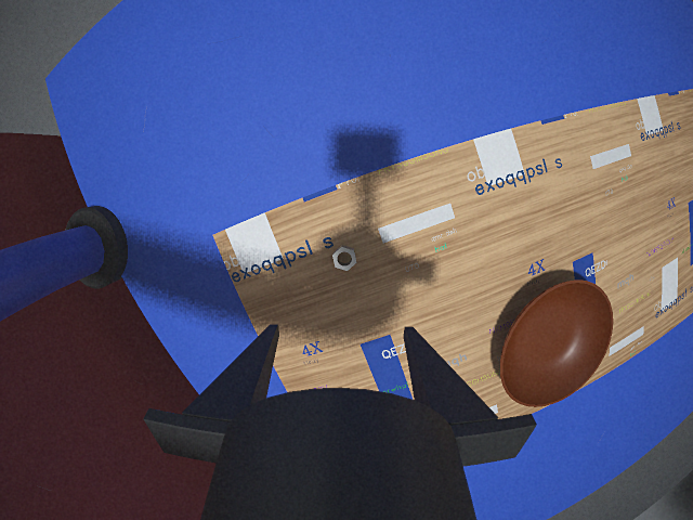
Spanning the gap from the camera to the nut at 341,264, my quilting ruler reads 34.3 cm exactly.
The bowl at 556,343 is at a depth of 37 cm.
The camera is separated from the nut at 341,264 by 34.3 cm.
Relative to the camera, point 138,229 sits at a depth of 34.6 cm.
